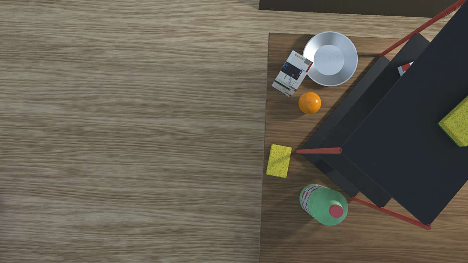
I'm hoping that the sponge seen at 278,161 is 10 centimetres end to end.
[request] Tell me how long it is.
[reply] about 8.8 centimetres
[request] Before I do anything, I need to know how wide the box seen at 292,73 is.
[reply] about 6.3 centimetres
